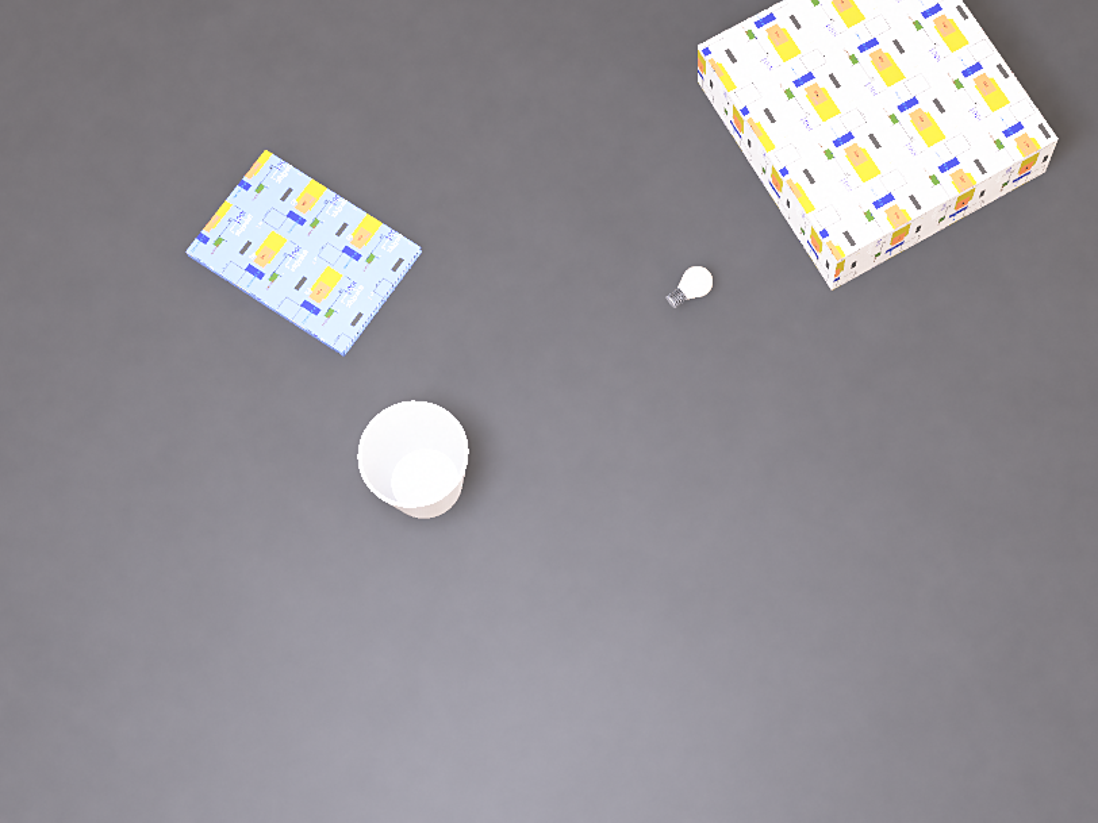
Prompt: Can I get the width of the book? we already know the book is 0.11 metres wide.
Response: 0.11 metres

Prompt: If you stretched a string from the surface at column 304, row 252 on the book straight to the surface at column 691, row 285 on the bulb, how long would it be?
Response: about 0.32 metres

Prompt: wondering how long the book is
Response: about 0.16 metres

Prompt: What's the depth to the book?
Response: about 1.83 metres

